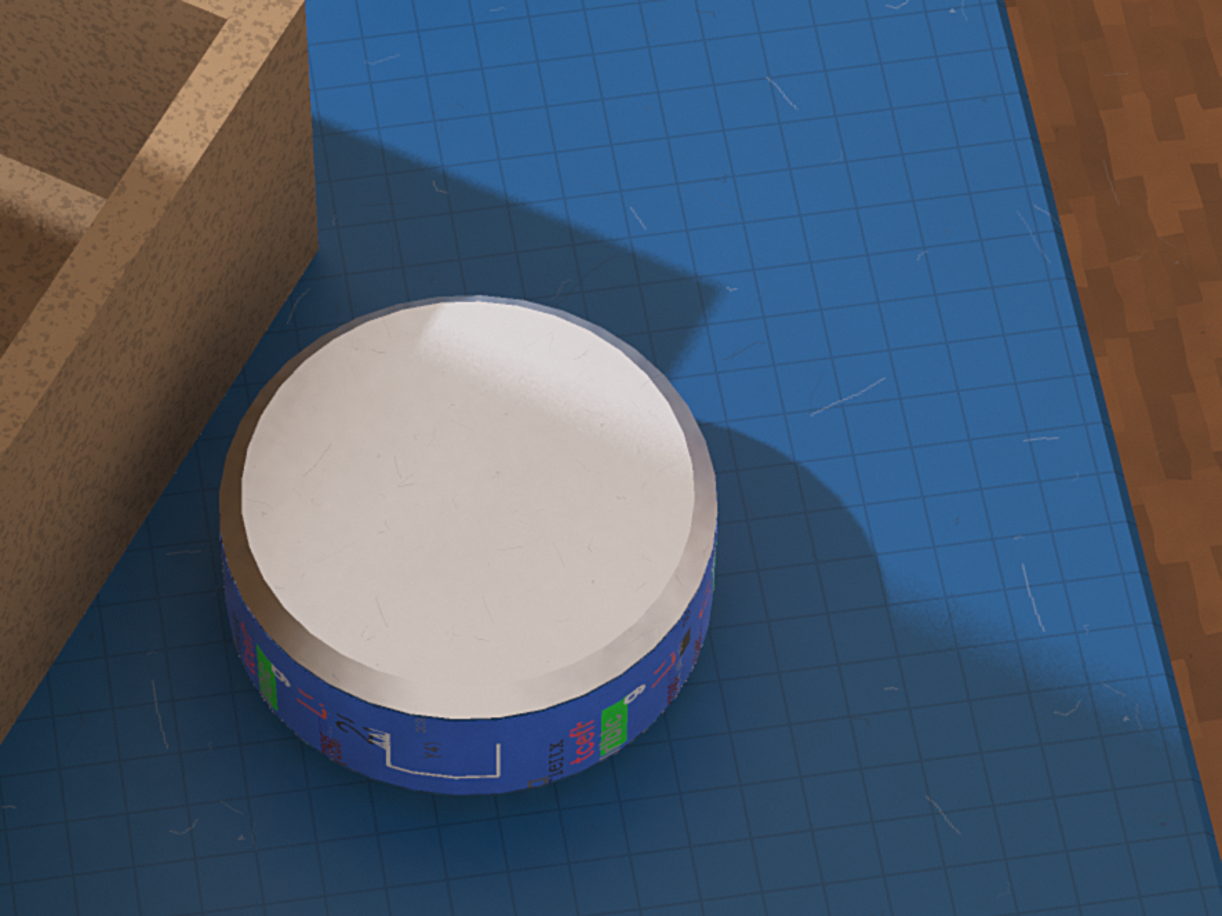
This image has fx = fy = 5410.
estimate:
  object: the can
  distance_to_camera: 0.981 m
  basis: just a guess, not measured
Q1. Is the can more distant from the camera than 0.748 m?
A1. yes

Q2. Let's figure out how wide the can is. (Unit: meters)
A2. 0.084

